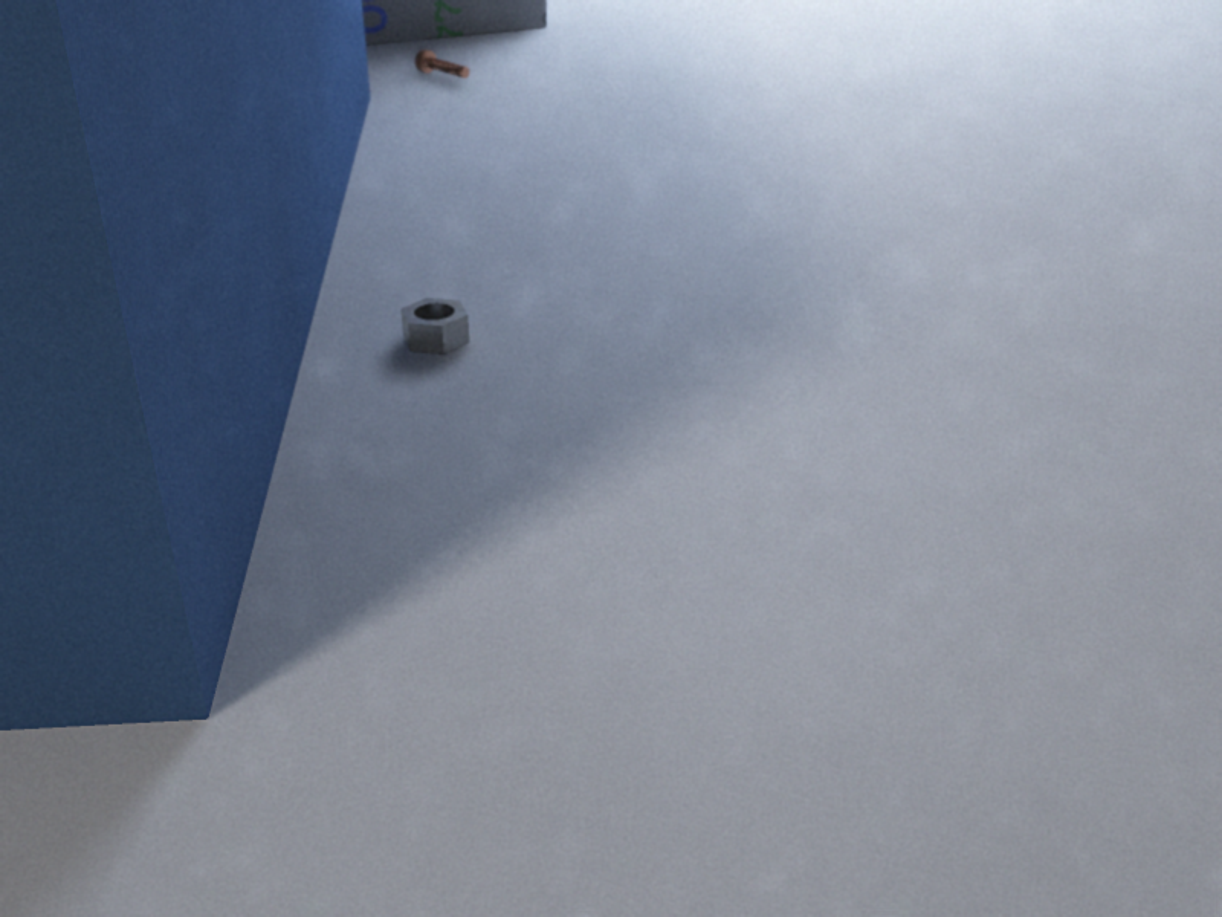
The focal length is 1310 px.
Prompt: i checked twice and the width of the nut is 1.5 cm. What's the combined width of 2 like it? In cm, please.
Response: 3 cm.

